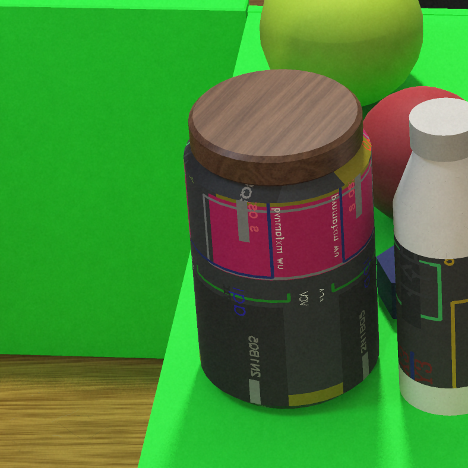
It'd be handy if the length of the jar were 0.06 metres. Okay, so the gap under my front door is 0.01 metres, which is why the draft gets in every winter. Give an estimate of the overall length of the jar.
about 0.15 metres

